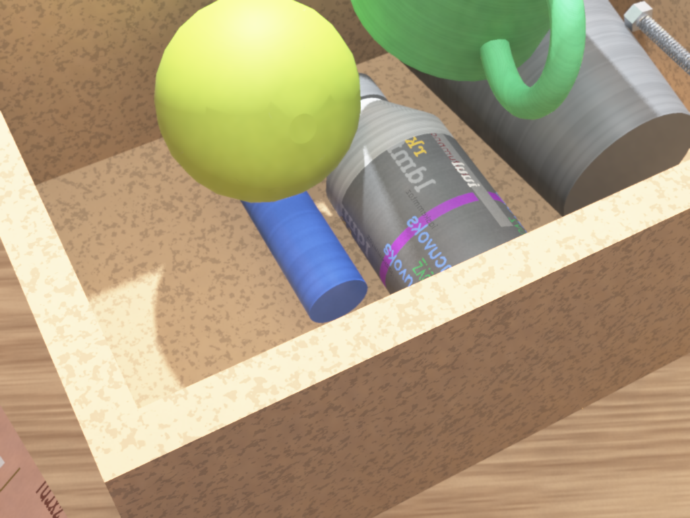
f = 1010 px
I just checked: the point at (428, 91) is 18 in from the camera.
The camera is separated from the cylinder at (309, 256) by 15 in.
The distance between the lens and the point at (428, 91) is 18 in.
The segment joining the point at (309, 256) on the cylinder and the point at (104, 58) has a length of 4 in.
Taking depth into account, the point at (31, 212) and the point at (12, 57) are 5 in apart.
